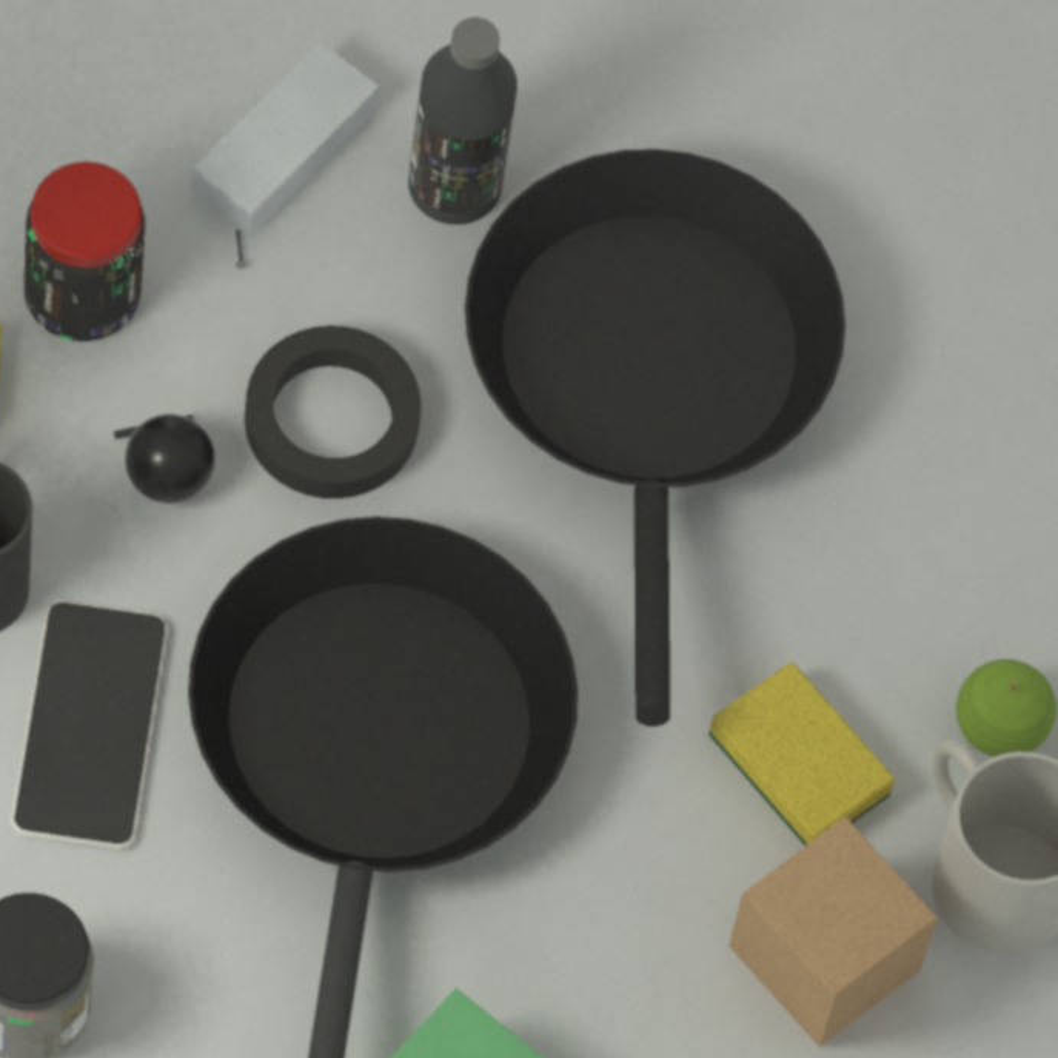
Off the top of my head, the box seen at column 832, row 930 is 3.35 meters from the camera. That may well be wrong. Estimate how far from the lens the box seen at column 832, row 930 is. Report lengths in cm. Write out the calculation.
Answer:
Actual span ≈ 10.9 cm
Endpoints: (767, 989), (896, 873)
Apparent span = sqrt((896 - 767)^2 + (989 - 873)^2) = 173 px
Focal length ≈ 7400 px
Depth = focal length * actual span / apparent span = 7400 * 10.9 / 173 = 466.2 cm
